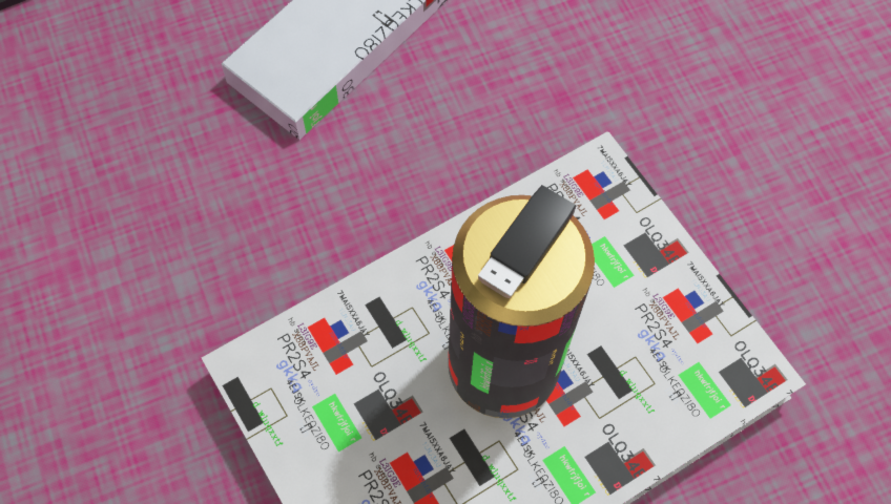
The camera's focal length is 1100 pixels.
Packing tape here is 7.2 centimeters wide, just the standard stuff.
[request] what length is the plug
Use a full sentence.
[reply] The overall length of the plug works out to 4.4 centimeters.
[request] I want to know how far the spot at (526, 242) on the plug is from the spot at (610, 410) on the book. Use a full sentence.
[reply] A straight line from the spot at (526, 242) on the plug to the spot at (610, 410) on the book would be 15.2 centimeters long.
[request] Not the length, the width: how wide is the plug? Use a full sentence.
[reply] The true width of the plug is 1.6 centimeters.
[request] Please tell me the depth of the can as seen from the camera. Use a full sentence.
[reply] The z-distance from the camera to the can is 40.3 centimeters.
